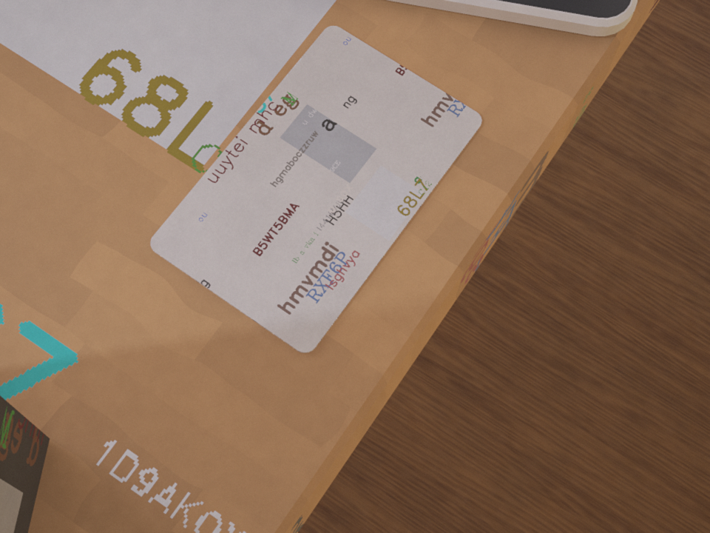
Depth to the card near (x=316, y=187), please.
309 mm

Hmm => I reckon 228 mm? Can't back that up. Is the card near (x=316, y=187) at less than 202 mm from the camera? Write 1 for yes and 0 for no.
0

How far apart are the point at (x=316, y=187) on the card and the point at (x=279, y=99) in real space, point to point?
29 mm

